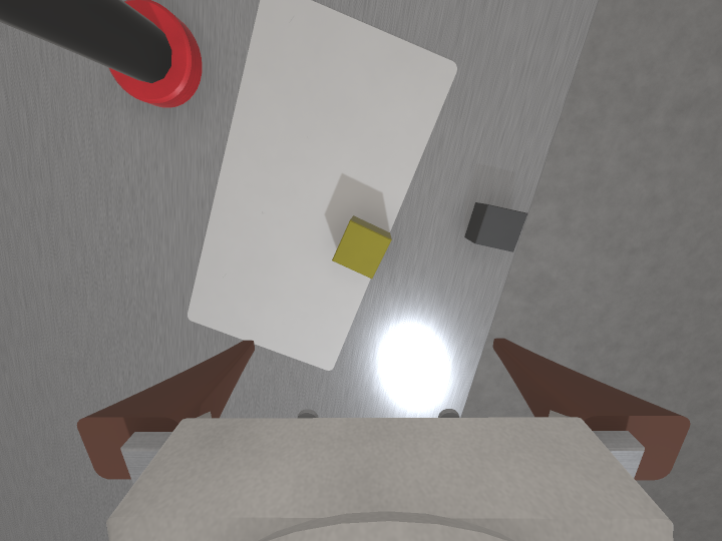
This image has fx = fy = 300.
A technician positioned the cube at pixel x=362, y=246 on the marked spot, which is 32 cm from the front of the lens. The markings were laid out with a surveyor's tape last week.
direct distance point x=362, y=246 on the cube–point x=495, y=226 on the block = 14.3 cm
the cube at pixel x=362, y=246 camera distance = 32 cm
